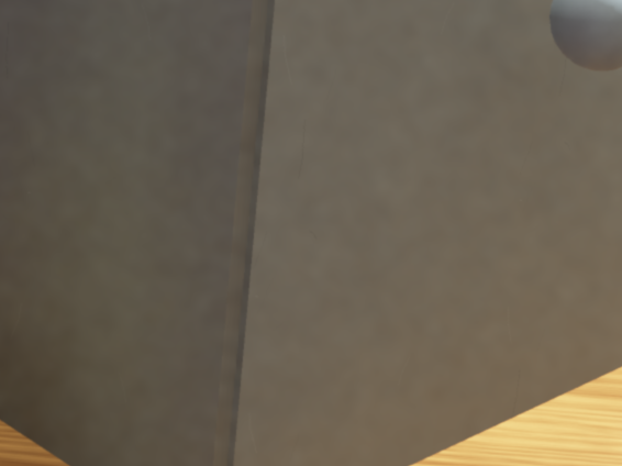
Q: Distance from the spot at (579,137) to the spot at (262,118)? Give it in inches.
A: Approximately 8.5in.
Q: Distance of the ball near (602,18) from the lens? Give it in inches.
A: Maybe 34.8in.
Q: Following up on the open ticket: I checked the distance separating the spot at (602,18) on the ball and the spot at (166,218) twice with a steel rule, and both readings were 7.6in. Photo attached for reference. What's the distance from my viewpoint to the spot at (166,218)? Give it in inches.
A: That's 35.6in.
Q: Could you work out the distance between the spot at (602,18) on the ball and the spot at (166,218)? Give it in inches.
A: 7.6in
